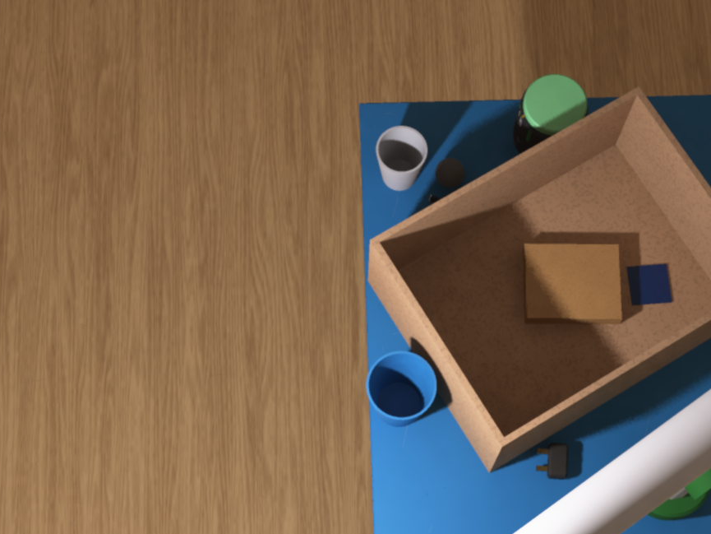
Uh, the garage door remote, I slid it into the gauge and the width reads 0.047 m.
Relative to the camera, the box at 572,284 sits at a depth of 2.1 m.
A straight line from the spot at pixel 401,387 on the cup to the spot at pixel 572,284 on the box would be 0.3 m long.
